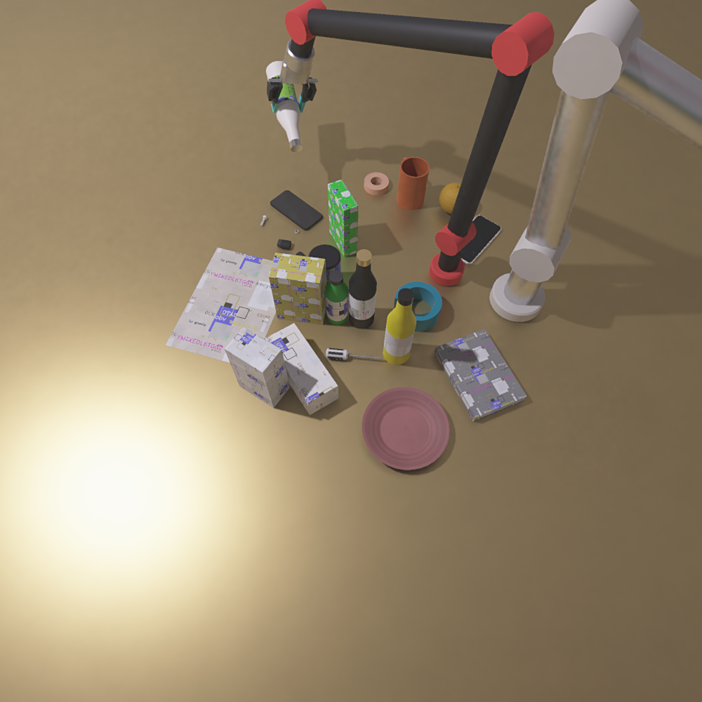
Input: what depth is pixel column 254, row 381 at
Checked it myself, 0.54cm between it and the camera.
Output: I think there's been a mix-up: it looks like 107.7cm, not 0.54cm.
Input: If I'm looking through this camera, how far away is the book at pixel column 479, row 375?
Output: Approx. 116.4cm.
